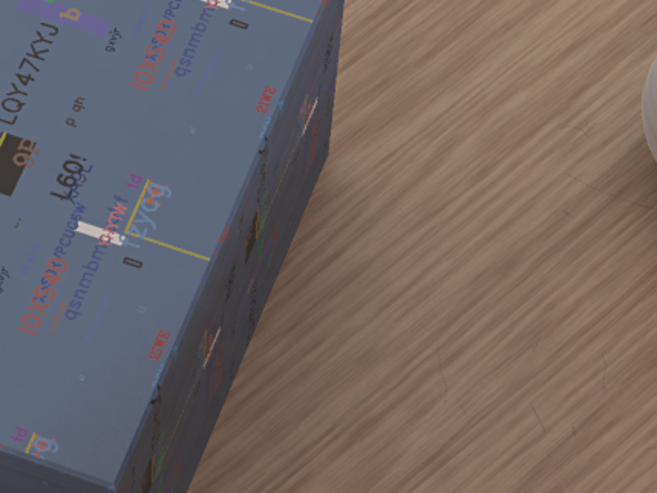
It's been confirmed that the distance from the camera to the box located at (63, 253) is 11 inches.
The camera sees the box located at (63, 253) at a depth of 11 inches.
